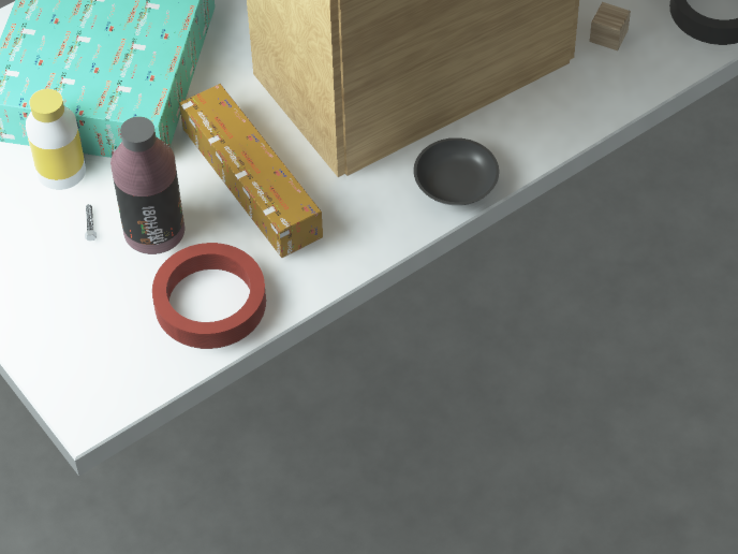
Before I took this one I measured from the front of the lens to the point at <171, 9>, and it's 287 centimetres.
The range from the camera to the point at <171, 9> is 287 centimetres.
